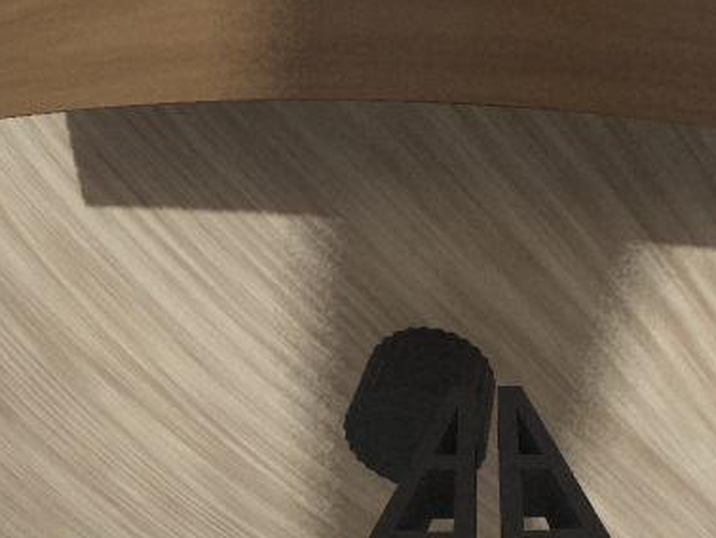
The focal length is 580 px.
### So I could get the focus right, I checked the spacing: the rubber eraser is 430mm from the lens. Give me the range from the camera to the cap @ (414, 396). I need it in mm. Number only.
102

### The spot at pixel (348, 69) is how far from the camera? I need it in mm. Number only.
67

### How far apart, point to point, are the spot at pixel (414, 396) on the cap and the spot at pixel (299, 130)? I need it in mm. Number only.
52

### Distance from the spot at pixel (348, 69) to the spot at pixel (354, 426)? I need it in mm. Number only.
70

